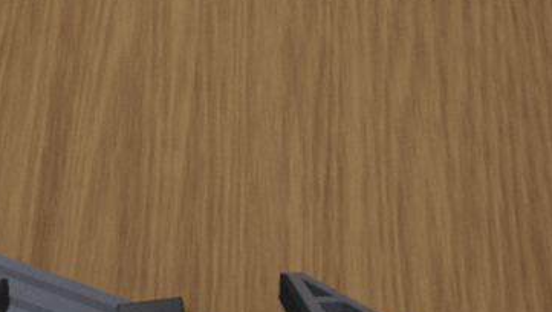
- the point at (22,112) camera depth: 28 cm
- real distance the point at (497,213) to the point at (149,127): 17 cm
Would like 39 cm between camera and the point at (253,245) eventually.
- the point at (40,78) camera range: 29 cm
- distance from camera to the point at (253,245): 27 cm
